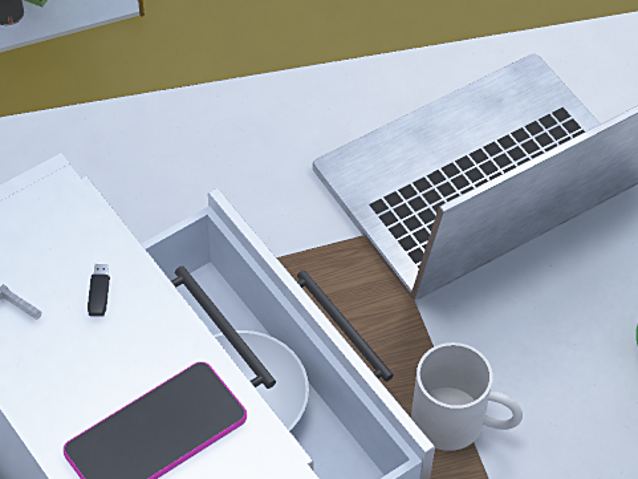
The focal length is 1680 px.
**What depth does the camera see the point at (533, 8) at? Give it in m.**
3.3 metres

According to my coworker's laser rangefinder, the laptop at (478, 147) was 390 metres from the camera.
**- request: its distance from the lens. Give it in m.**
About 1.9 metres, going by the photo. Is 390 metres a typo?

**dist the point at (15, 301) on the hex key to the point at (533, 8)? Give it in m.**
2 metres

